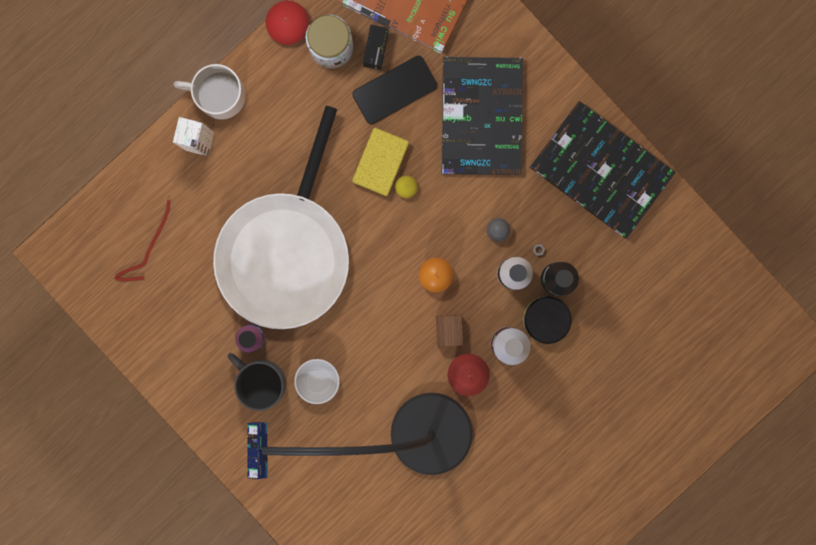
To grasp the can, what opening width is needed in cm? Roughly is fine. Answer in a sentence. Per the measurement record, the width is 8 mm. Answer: About 8 centimetres, going by the photo. Is 8 mm a typo?
